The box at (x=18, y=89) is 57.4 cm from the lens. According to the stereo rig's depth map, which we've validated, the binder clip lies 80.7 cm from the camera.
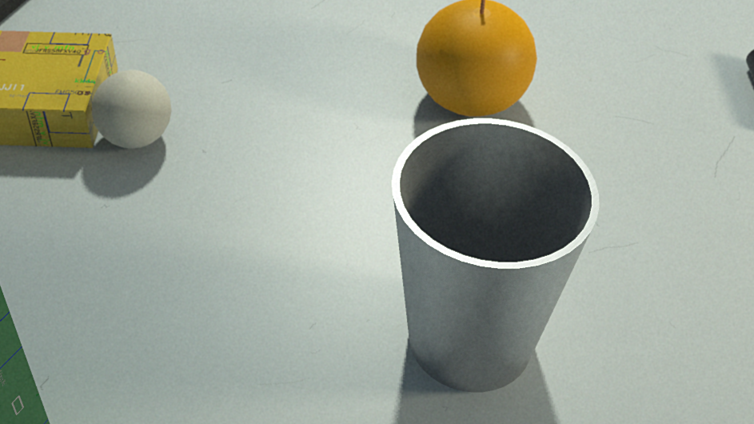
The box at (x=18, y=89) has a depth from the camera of 57.4 cm.
